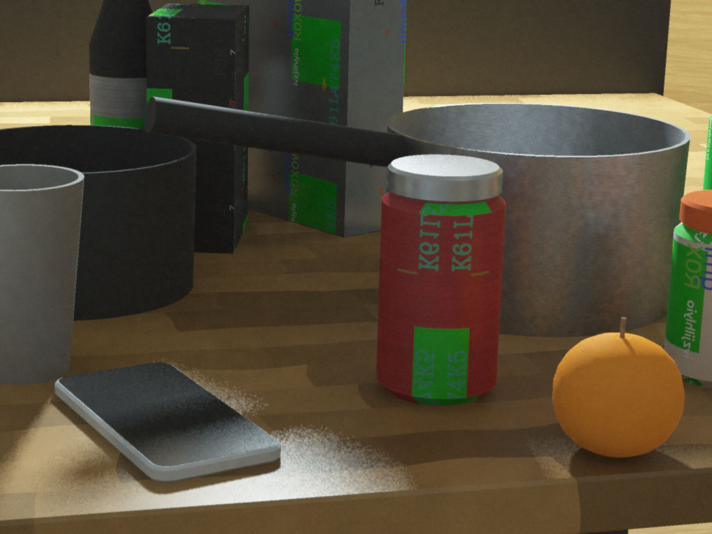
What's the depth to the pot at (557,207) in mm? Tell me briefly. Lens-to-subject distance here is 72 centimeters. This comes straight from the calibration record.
From what you told me, 720 mm.

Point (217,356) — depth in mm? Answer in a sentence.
The camera is 697 mm from point (217,356).

